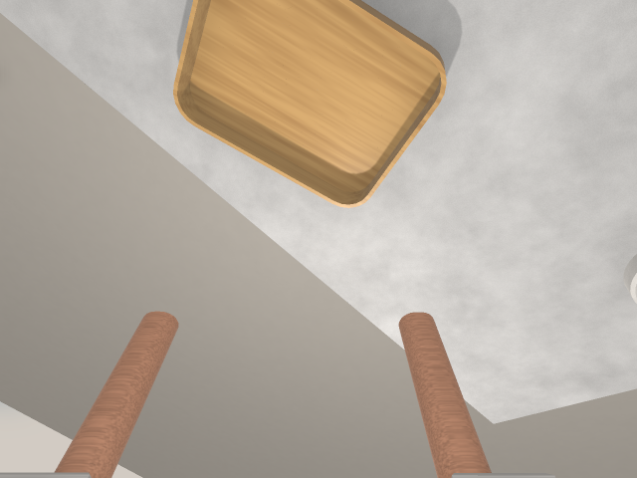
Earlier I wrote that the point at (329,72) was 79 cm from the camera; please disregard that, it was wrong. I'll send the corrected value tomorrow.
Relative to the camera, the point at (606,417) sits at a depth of 183 cm.
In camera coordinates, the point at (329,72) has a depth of 33 cm.
